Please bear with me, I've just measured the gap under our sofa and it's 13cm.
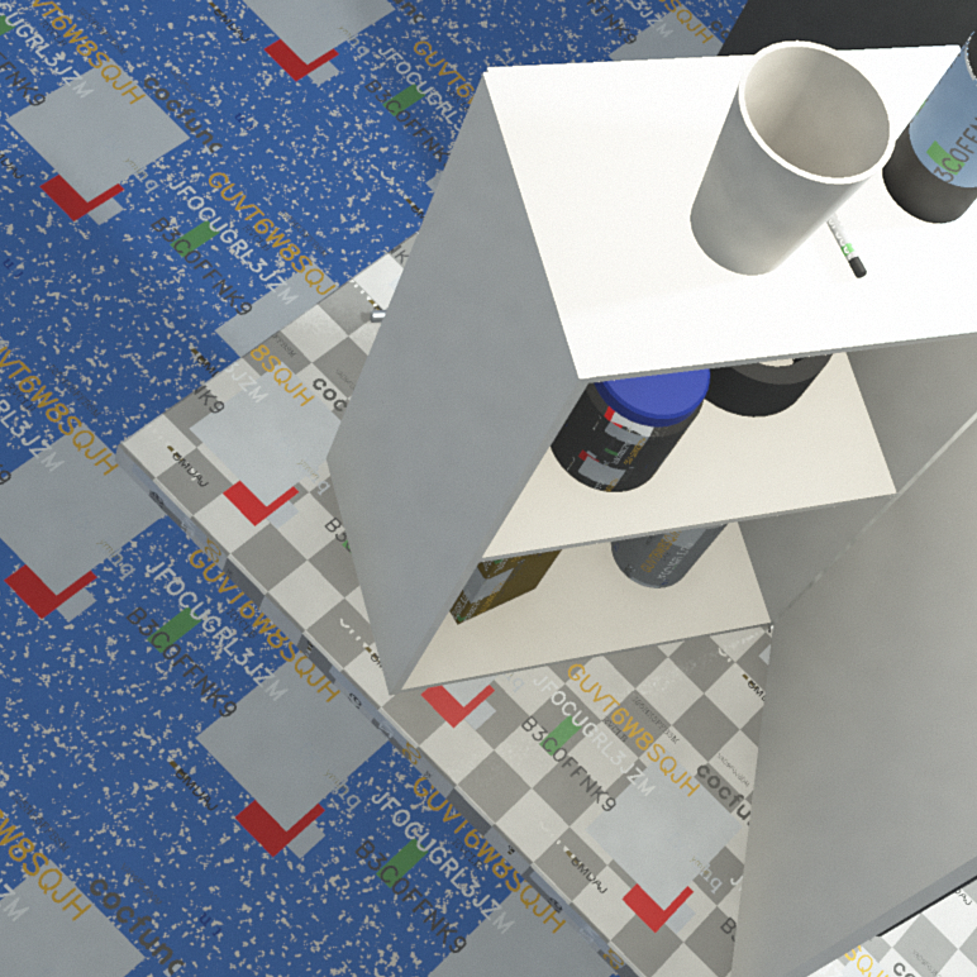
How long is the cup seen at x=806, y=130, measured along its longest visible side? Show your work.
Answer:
Depth ≈ 111.7 cm
Opposite edges: (693, 236), (861, 69)
Size in pixels = √((861 - 693)² + (236 - 69)²) = 237 px
Focal length ≈ 2050 px
Actual size = depth × size in pixels / focal length = 111.7 × 237 / 2050 = 12.9 cm
